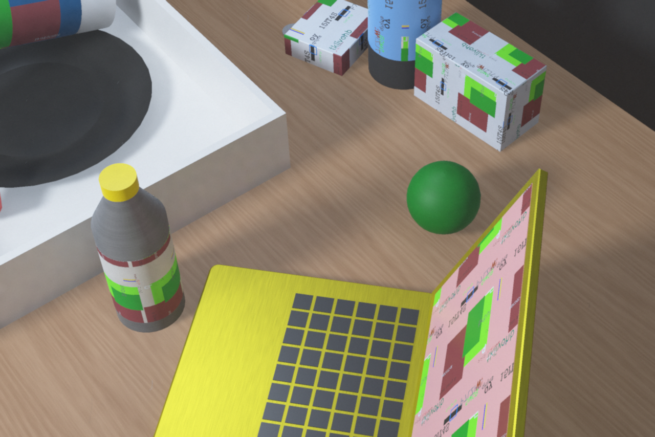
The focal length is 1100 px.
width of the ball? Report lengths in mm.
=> 67mm.
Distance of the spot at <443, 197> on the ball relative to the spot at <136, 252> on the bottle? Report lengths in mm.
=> 280mm.
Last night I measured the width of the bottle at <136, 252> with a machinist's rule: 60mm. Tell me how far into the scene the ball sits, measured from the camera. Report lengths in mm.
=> 967mm.
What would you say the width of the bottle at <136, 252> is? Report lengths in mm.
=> 60mm.
